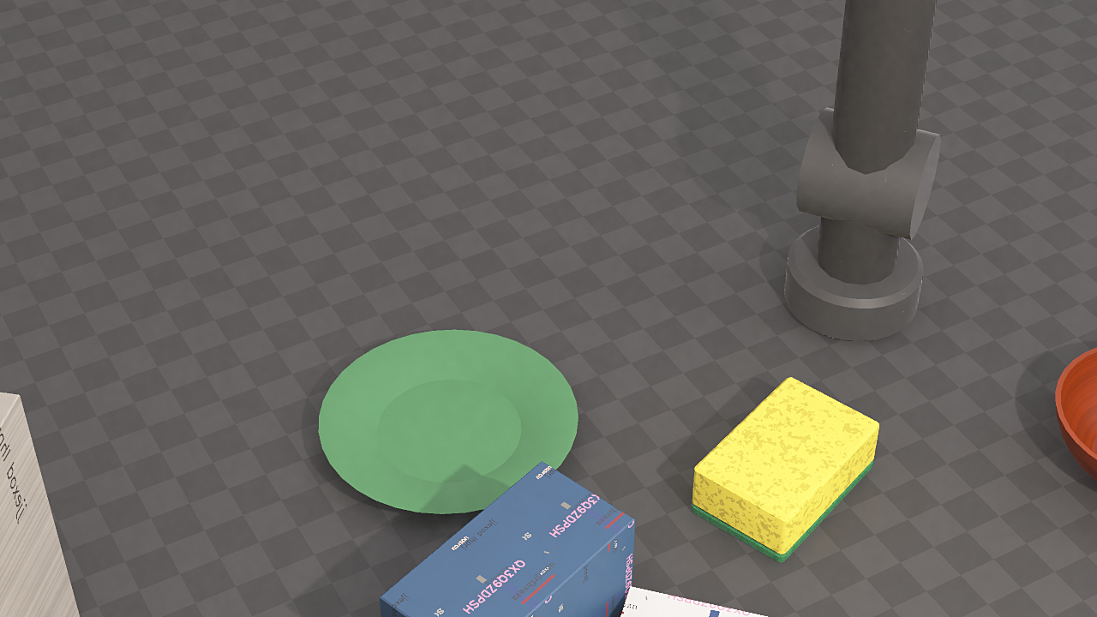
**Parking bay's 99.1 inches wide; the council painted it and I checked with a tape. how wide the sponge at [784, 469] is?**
~2.8 inches.

